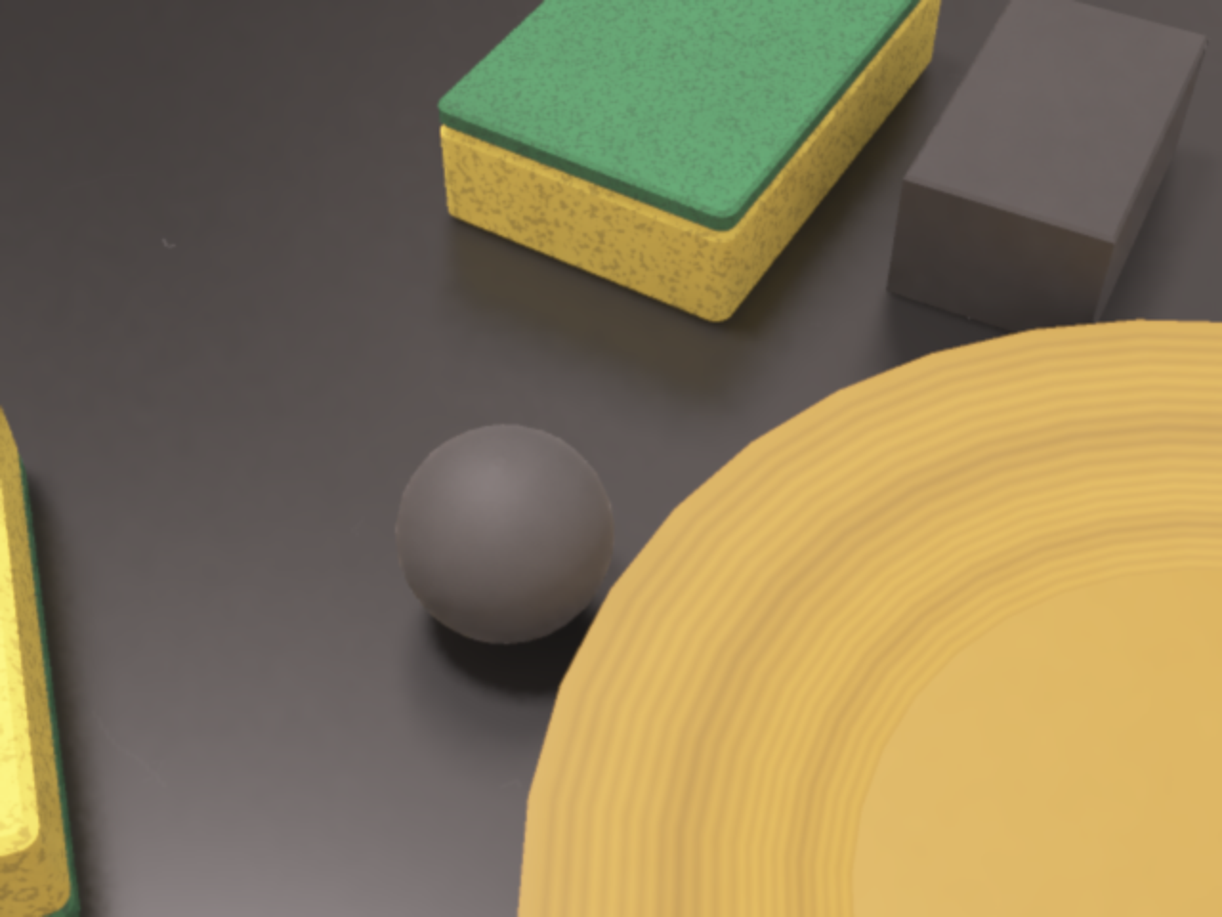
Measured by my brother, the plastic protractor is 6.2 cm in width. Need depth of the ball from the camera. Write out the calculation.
Physical span ≈ 3.8 cm
Edge pixels: (409, 485), (602, 582)
Apparent span = sqrt((602 - 409)^2 + (582 - 485)^2) = 216 px
Focal length ≈ 1760 px
Depth = focal length * physical span / apparent span = 1760 * 3.8 / 216 = 31.0 cm
